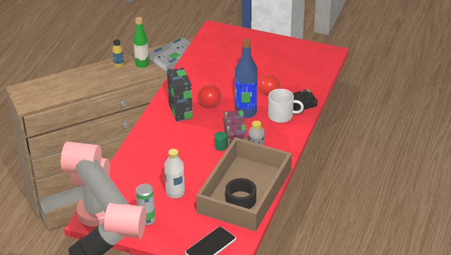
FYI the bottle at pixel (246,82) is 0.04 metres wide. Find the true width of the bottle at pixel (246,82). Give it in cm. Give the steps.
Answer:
Physical size ≈ 4.0 cm (from the question)
So the width is 4.0 cm.
